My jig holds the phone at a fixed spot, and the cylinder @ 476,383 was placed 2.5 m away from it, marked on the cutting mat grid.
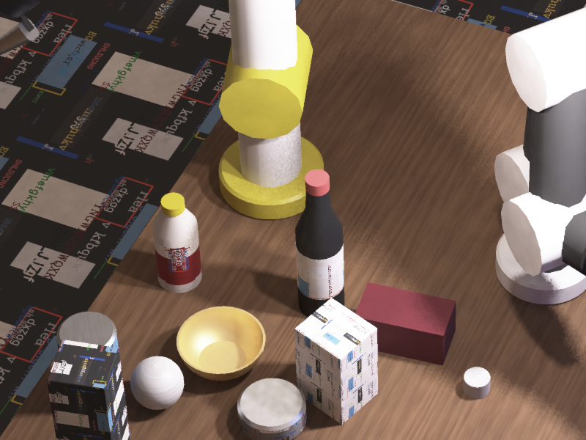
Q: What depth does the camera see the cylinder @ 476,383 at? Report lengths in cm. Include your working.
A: Depth ≈ 250.0 cm (your figure)
There's nothing to calculate: the depth is 250.0 cm.
